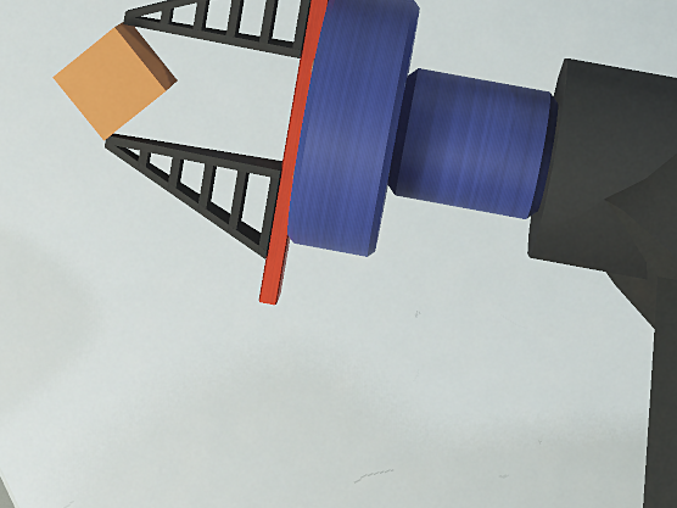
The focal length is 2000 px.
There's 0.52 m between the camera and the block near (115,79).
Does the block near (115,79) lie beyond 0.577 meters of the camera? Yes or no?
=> no
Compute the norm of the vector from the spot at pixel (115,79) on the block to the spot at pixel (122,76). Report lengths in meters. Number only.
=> 0.002
